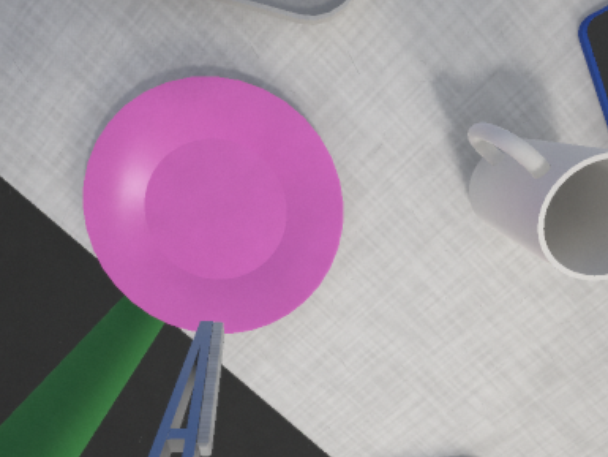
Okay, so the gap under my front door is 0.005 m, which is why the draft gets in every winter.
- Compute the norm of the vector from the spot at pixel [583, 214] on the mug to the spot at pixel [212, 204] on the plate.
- 0.259 m
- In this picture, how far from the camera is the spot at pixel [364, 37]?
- 0.319 m
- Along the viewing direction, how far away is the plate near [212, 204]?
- 0.343 m
